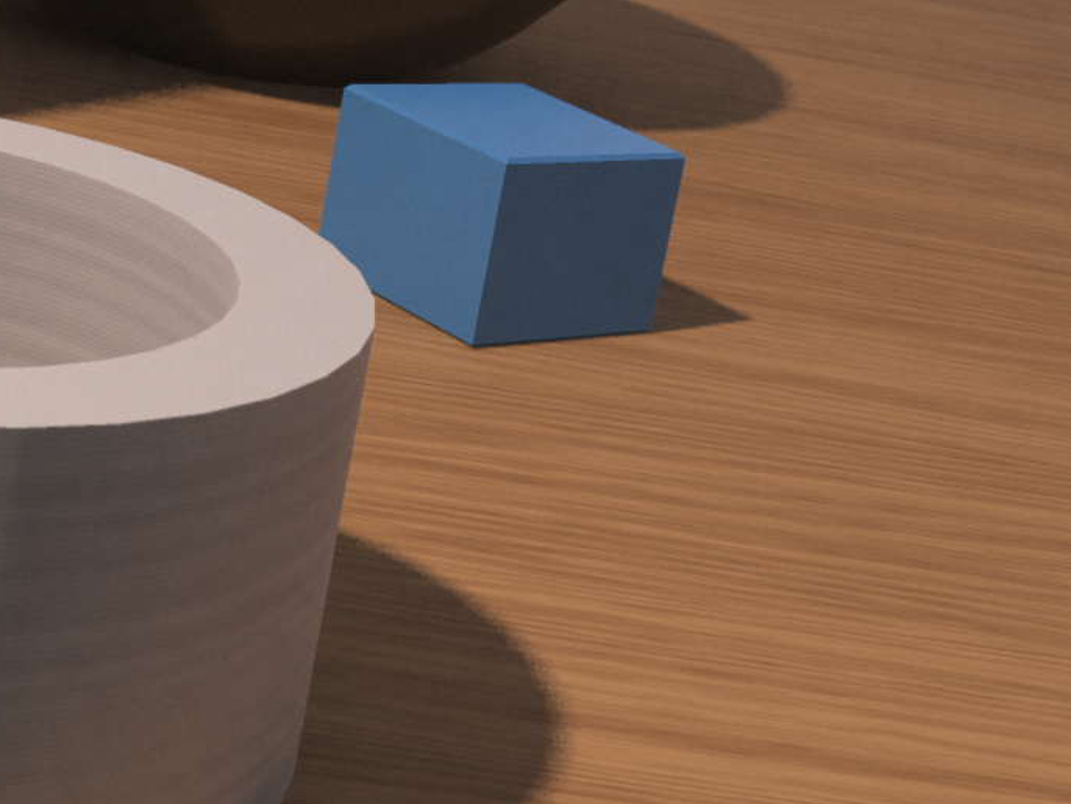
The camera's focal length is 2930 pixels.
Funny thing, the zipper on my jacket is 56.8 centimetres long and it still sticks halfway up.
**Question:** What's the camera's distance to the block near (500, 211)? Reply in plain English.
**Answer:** Around 43.6 centimetres.

